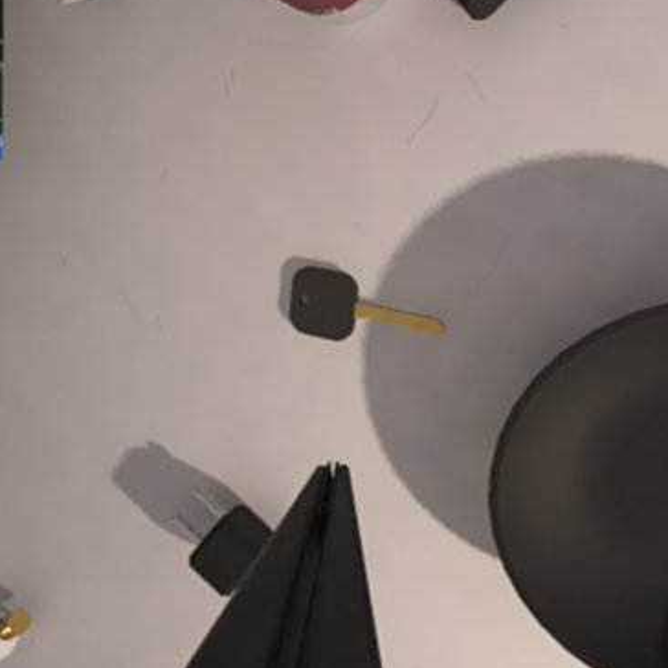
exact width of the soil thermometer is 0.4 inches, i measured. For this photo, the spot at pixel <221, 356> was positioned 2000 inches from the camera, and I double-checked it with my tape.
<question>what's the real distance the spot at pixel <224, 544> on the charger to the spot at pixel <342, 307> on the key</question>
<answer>4.2 inches</answer>
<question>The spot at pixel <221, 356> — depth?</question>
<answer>2000 inches can't be right. It looks like about 10.4 inches.</answer>
